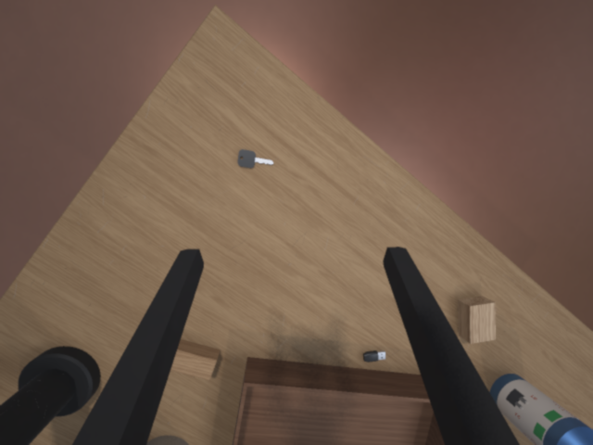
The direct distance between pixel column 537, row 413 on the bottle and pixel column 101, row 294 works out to 24.7 in.
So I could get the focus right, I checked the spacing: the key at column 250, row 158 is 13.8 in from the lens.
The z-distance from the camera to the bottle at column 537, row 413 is 14.5 in.
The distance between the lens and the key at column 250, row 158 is 13.8 in.
